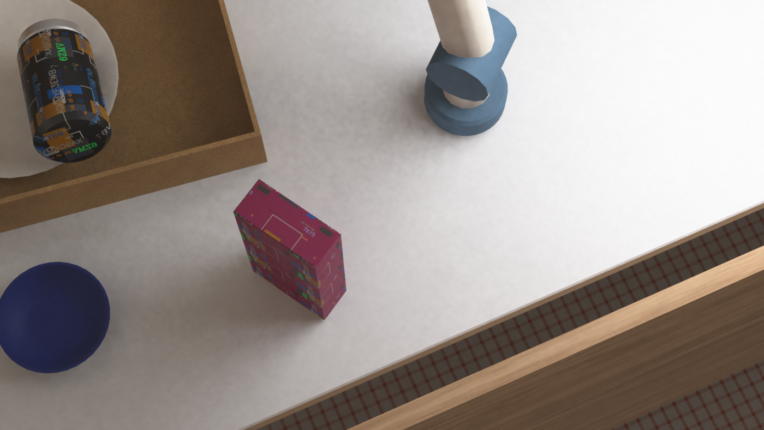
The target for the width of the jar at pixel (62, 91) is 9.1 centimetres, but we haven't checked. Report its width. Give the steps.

Distance ≈ 130.3 cm
Opposite edges: (25, 99), (99, 81)
Span in pixels = √((99 − 25)² + (99 − 81)²) = 76 px
Focal length ≈ 1280 px
Physical span = distance × span in pixels ÷ focal length = 130.3 × 76 ÷ 1280 = 7.7 cm
